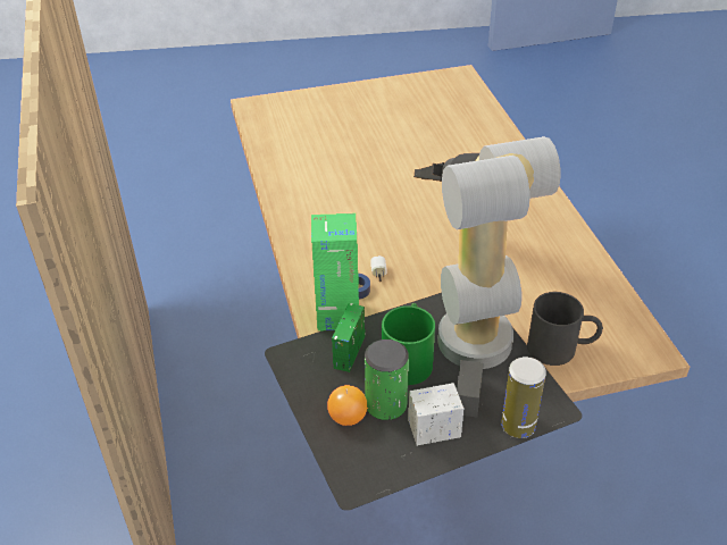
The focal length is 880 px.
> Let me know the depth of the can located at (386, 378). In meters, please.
Measured from the camera, the can located at (386, 378) is 1.32 m away.
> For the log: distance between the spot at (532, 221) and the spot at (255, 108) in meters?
The distance from the spot at (532, 221) to the spot at (255, 108) is 0.74 m.
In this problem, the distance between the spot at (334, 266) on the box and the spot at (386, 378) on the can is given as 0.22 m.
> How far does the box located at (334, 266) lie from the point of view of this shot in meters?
The camera depth at the box located at (334, 266) is 1.42 m.
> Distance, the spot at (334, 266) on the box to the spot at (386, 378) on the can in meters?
The spot at (334, 266) on the box and the spot at (386, 378) on the can are 0.22 m apart.
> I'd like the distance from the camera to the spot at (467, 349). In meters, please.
The spot at (467, 349) sits 1.44 m from the camera.
